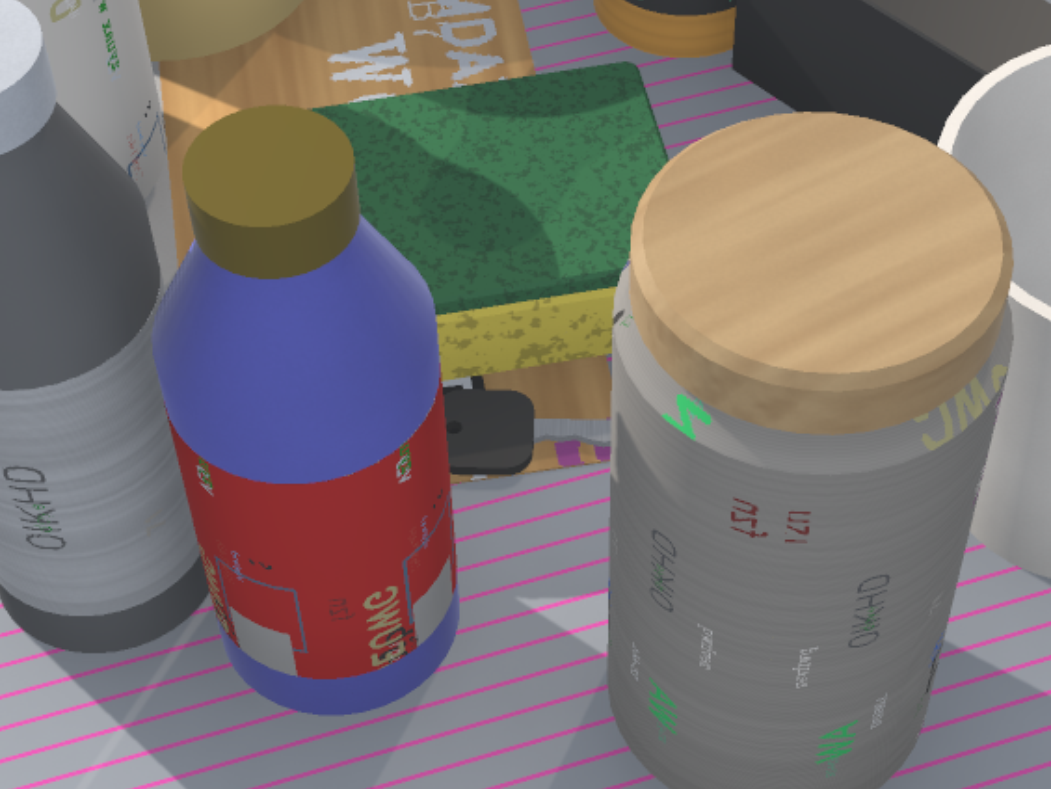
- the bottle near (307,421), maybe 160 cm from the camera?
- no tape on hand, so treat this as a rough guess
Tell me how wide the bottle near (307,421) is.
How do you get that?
Distance from the camera ~ 41.4 cm
Opposite edges: (170, 422), (441, 397)
Apparent span = sqrt((441 - 170)**2 + (422 - 397)**2) = 272 px
Focal length ~ 2190 px
True span = distance from the camera * apparent span / focal length = 41.4 * 272 / 2190 = 5.1 cm
